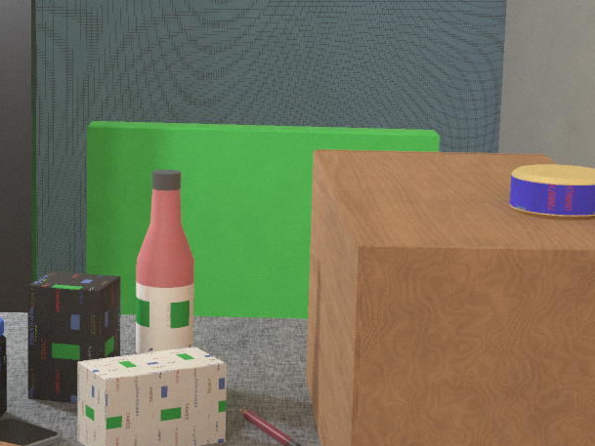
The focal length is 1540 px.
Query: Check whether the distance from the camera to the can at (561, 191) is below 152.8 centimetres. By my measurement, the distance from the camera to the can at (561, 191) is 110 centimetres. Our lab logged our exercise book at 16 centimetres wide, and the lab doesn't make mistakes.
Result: yep
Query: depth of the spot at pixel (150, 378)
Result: 122 centimetres
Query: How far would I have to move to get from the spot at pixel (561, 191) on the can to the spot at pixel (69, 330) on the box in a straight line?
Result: 47.3 centimetres
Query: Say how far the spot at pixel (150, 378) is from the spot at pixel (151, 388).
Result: 0.9 centimetres
